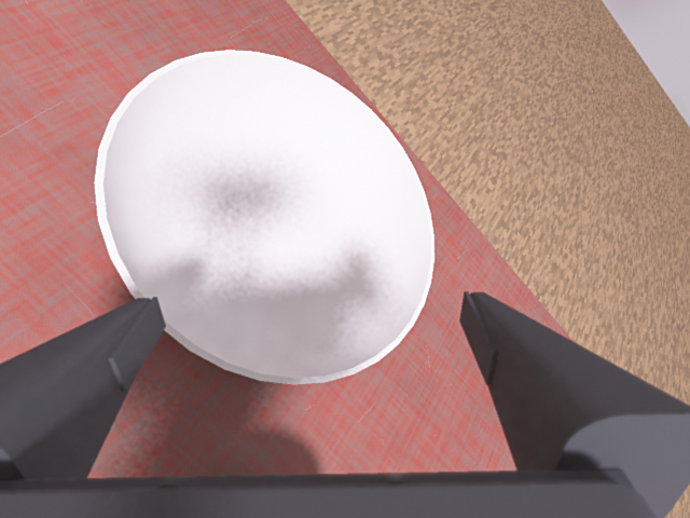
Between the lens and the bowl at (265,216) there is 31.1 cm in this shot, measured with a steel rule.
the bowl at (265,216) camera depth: 31.1 cm
